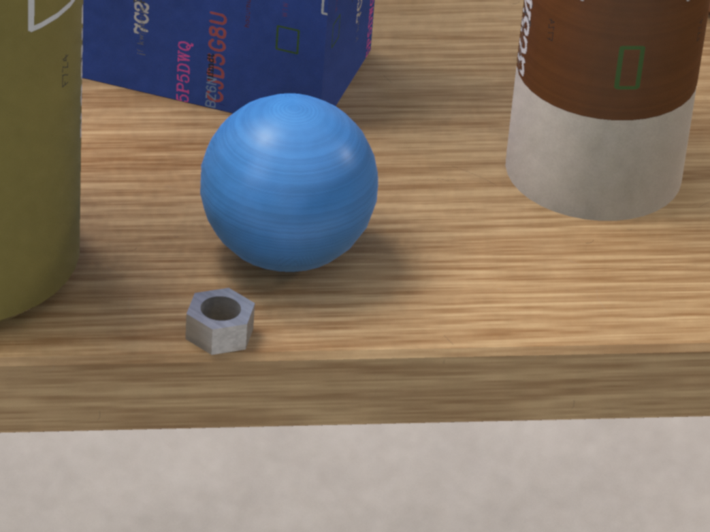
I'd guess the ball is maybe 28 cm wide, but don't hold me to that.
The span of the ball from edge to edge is 6 cm.
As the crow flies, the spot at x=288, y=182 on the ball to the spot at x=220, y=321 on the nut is 5 cm.
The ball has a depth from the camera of 93 cm.
